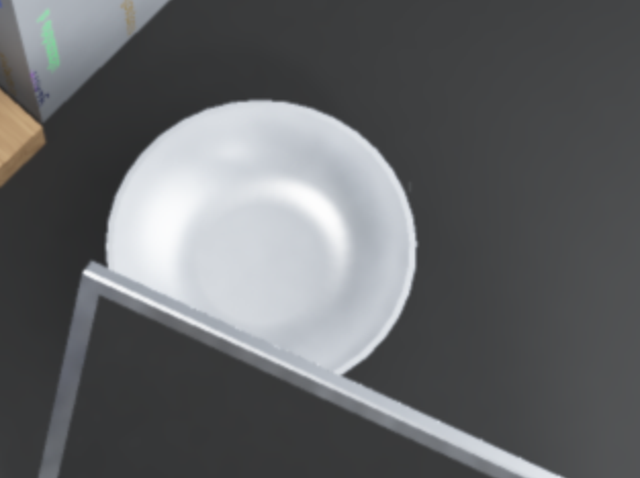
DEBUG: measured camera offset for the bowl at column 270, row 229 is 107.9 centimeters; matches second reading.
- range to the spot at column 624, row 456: 105.3 centimeters
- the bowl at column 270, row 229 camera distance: 107.9 centimeters
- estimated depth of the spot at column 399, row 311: 103.3 centimeters
